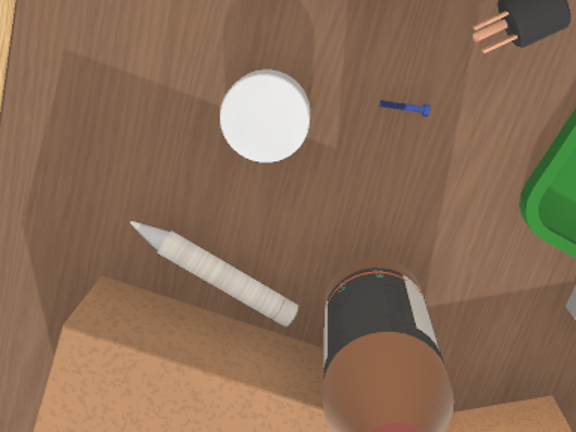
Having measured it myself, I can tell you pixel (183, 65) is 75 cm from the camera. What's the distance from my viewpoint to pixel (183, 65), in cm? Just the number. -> 75
